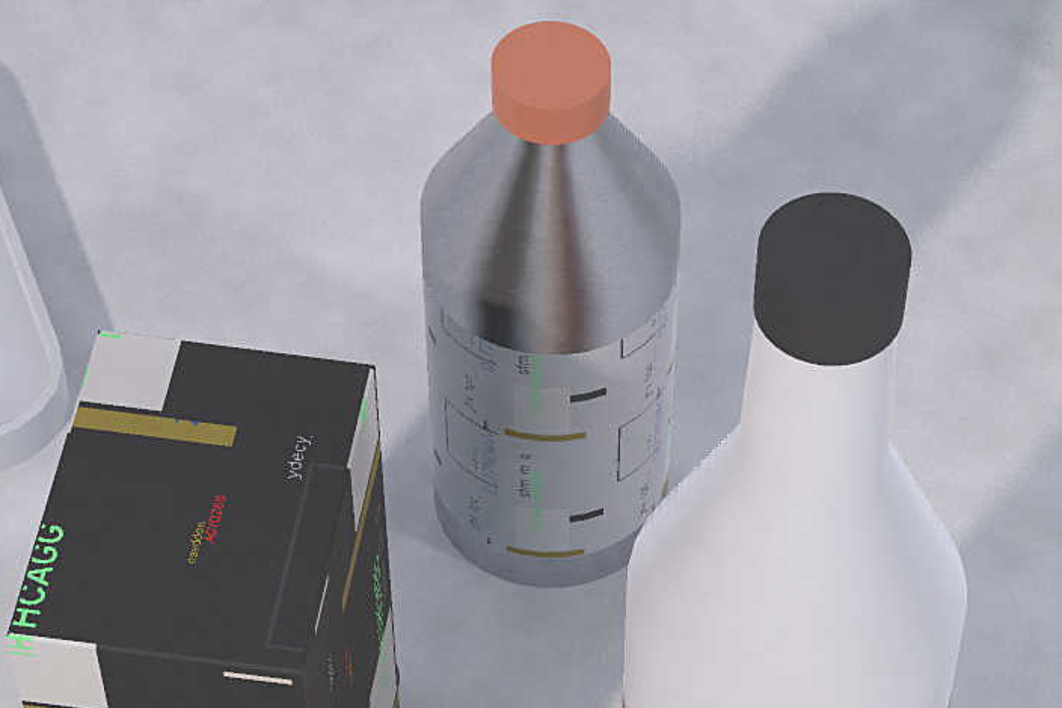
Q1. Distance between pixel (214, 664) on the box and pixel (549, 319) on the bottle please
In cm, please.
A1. About 16 cm.

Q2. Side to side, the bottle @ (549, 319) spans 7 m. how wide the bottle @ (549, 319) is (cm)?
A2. 7 m can't be right. It looks like about 7 cm.

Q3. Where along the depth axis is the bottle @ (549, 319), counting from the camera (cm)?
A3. About 84 cm.

